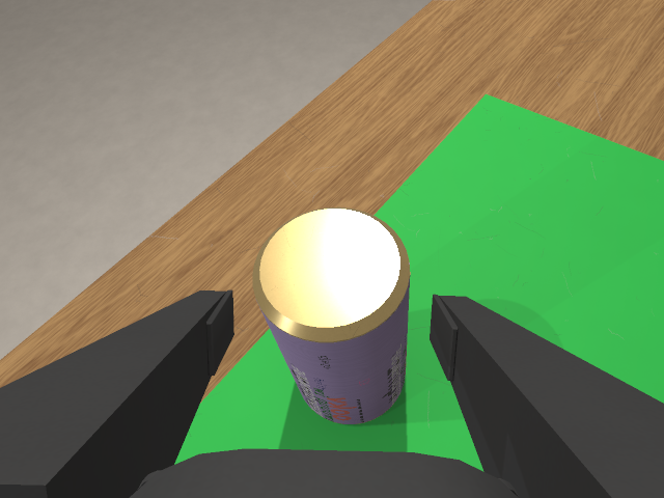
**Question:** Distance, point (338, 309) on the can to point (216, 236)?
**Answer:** About 21cm apart.

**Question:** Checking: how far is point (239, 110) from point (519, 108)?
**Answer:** They're about 145.5cm apart.

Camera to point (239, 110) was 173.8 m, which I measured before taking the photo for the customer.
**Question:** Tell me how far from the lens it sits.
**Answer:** 173.8 m can't be right. It looks like about 173.8cm.

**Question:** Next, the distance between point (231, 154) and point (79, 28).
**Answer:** Looks like 117.3cm.

